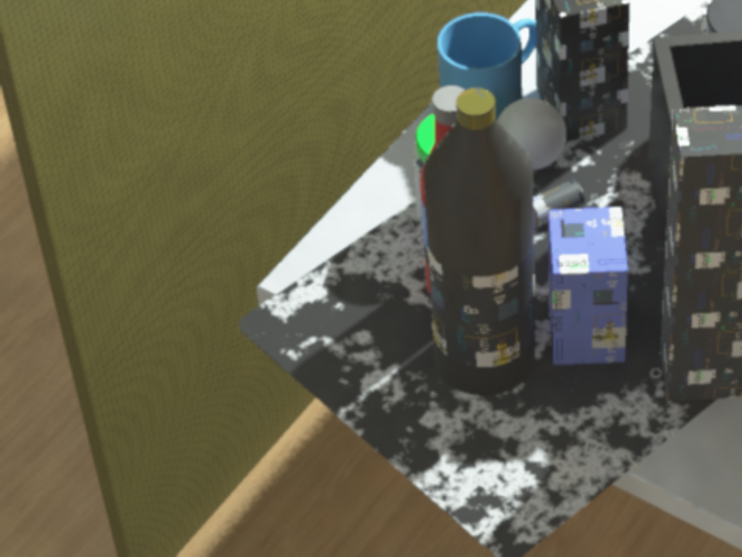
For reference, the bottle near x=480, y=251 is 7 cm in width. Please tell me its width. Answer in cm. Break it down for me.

True size ≈ 7.0 cm, as given
No estimate is needed, so the answer is 7.0 cm.
